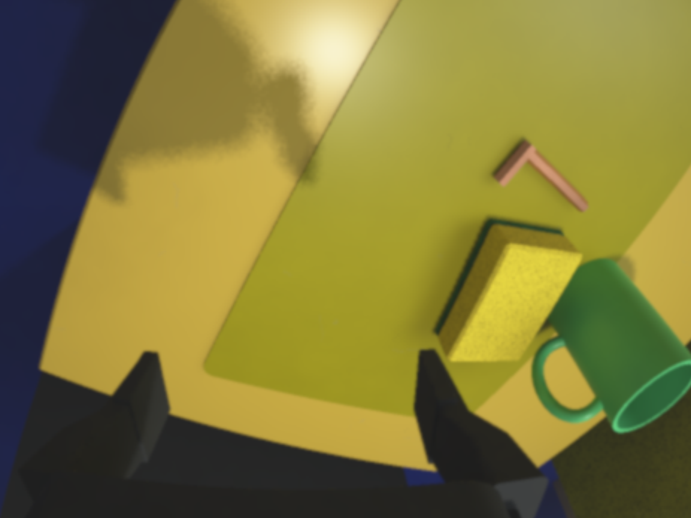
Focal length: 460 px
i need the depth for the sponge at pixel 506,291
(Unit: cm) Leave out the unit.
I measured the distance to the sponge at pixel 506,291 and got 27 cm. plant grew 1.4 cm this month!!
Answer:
27
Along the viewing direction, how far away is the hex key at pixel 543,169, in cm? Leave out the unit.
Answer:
25
